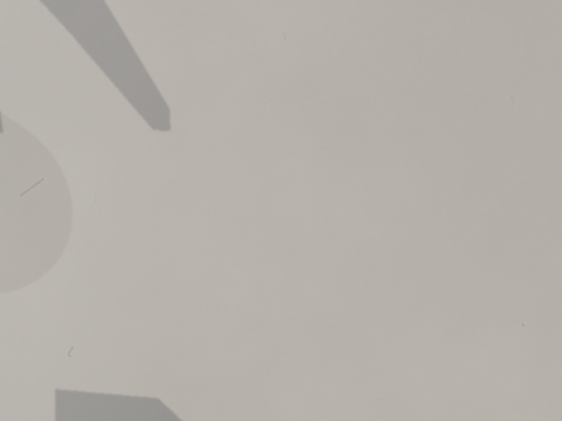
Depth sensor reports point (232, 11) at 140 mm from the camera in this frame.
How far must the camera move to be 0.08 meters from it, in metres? 0.06
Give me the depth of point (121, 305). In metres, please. 0.164
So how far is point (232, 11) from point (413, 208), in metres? 0.062
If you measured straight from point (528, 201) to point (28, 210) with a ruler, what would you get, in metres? 0.118
